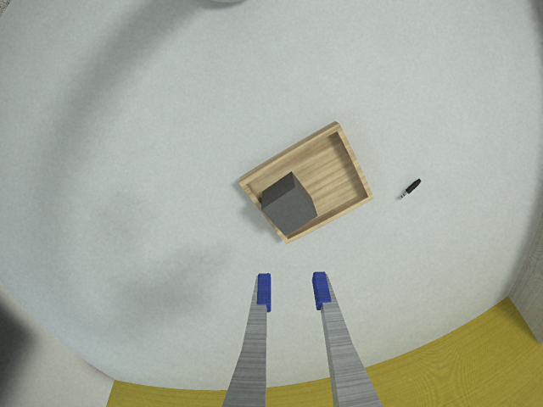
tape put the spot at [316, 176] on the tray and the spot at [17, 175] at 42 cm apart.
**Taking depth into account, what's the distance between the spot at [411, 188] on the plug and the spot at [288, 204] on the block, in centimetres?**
13.6 cm

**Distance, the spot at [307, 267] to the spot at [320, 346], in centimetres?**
22.5 cm

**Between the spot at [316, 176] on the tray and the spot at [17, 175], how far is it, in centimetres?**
42 cm

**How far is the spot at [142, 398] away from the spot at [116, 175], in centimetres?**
86.8 cm

